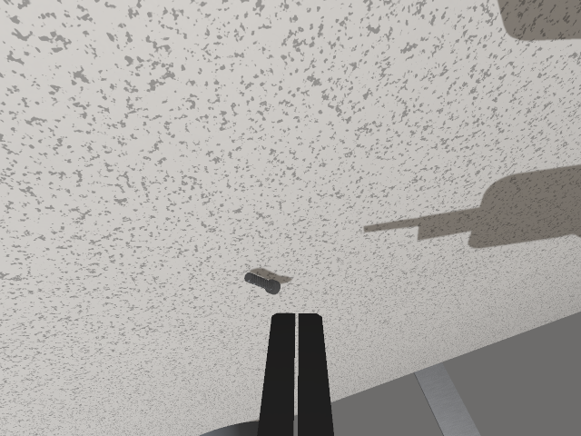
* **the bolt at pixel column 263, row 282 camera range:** 0.14m
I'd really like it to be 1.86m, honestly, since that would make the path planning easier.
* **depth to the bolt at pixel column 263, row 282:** 0.14m
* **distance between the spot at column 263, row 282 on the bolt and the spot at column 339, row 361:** 0.18m
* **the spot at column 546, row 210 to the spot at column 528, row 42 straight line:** 0.11m
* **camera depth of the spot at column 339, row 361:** 0.29m
